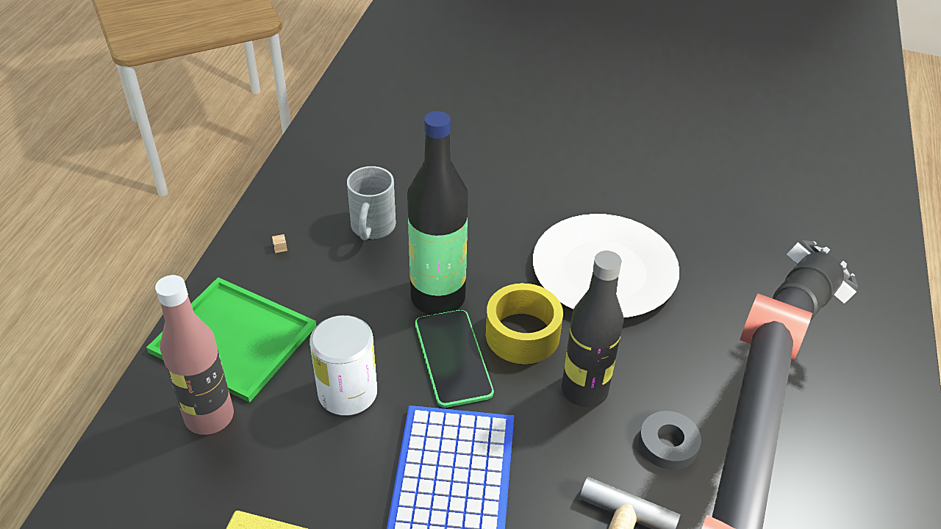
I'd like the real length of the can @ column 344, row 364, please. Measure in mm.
125 millimetres

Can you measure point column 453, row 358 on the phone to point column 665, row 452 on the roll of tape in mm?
291 millimetres

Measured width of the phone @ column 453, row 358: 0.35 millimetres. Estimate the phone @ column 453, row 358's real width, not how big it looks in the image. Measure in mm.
About 72 millimetres, going by the photo. Is 0.35 millimetres a typo?

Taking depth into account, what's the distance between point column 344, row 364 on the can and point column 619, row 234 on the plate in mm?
499 millimetres

